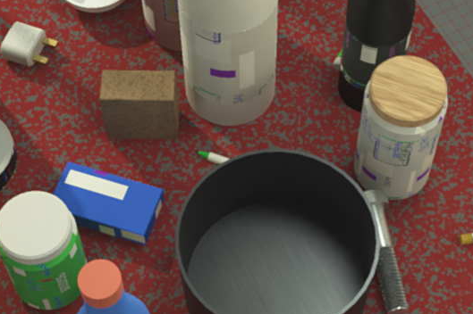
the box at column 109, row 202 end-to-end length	0.098 meters.
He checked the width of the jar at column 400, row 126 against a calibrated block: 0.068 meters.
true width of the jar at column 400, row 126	0.068 meters.
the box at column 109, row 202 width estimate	0.053 meters.
